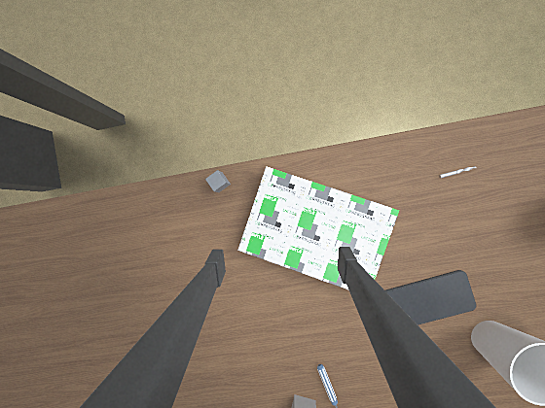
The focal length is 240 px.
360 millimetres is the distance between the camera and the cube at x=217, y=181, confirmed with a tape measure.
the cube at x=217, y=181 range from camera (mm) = 360
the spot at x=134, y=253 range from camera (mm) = 398
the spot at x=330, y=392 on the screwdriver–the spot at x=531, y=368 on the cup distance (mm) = 269
